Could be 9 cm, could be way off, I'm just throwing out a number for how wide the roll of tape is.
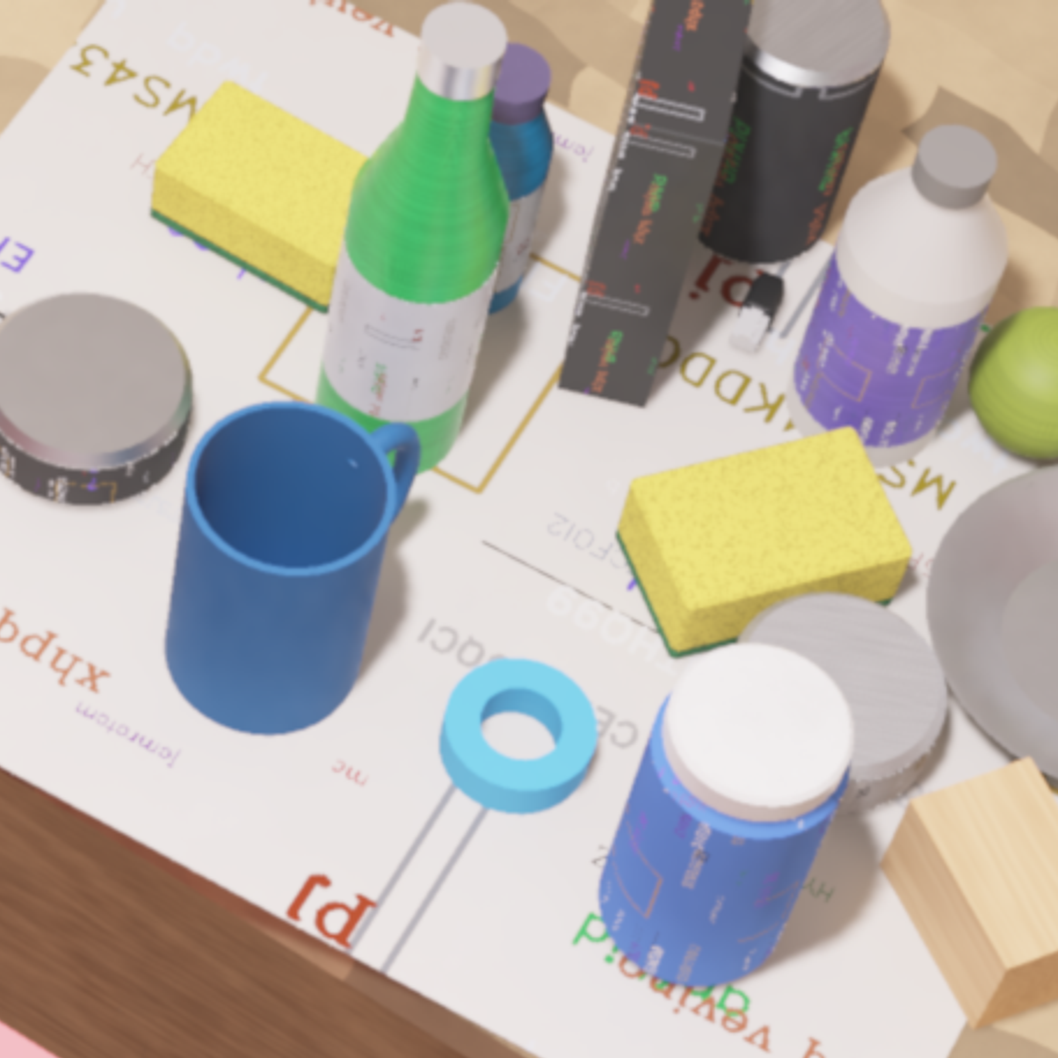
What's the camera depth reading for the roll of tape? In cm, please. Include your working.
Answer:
Actual size ~ 5.8 cm
Edge pixels: (446, 712), (591, 760)
Size in pixels = sqrt((591 - 446)**2 + (760 - 712)**2) = 153 px
Focal length ~ 3930 px
Depth = focal length * actual size / size in pixels = 3930 * 5.8 / 153 = 149.0 cm
